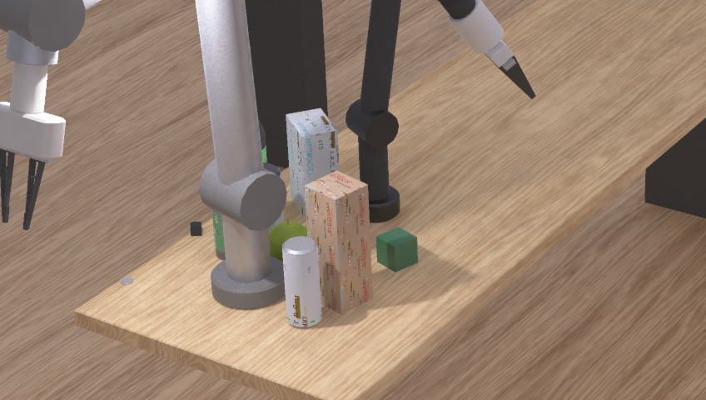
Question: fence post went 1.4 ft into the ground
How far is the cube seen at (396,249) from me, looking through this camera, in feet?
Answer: 10

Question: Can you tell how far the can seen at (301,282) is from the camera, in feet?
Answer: 10

